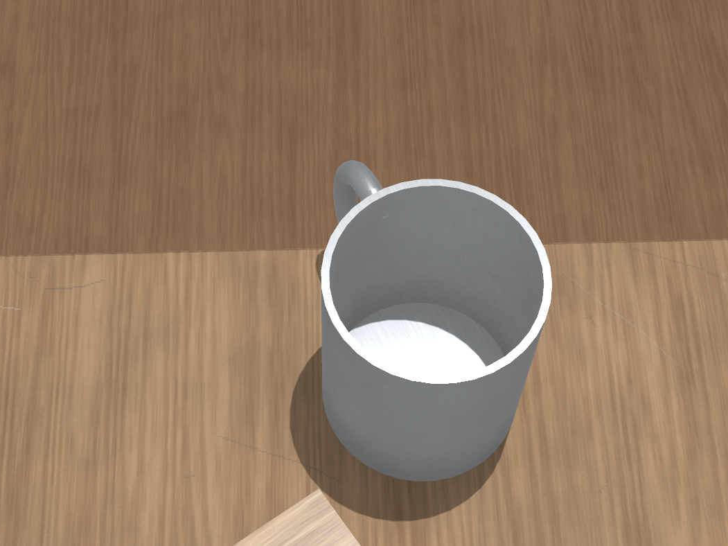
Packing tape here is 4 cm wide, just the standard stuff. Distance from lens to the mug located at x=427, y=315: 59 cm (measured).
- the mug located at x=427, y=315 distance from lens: 59 cm
